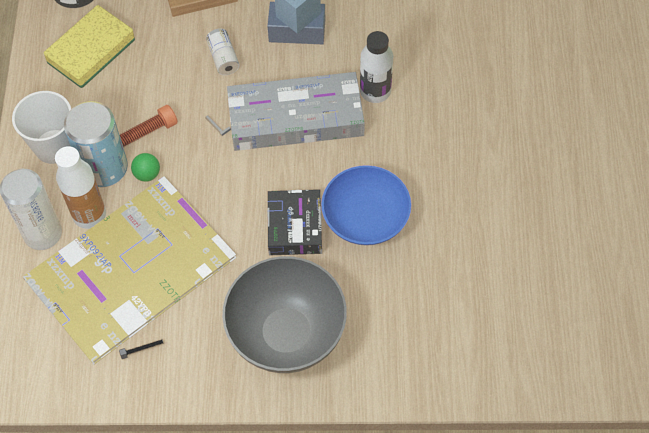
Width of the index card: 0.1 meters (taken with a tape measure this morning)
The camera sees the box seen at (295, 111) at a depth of 1.68 meters.
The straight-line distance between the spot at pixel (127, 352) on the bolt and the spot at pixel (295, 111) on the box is 0.41 meters.
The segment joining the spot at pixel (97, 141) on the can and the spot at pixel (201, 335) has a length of 0.29 meters.
